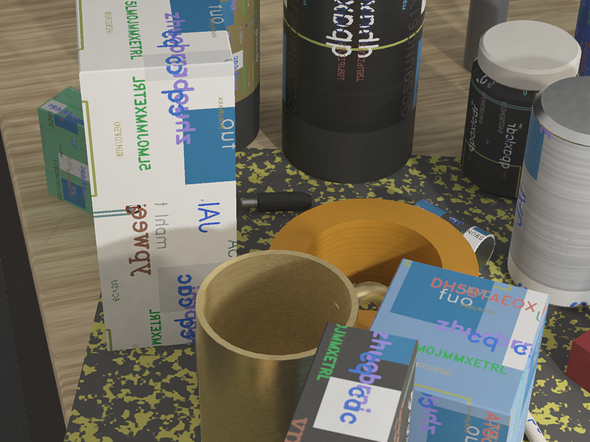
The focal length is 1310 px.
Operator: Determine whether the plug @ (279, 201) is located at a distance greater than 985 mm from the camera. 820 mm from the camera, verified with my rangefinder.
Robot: no
